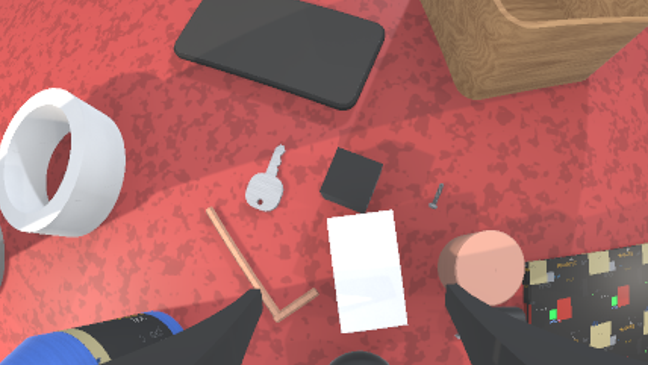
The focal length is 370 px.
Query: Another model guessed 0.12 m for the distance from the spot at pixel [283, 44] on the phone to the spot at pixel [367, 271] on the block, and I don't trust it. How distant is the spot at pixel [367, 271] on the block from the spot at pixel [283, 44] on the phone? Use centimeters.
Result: 15.9 cm
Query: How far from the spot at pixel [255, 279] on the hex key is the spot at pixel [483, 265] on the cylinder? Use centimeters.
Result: 13.1 cm
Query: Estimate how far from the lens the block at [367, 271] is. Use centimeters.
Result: 17.6 cm
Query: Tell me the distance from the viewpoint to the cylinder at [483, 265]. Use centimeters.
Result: 16.9 cm
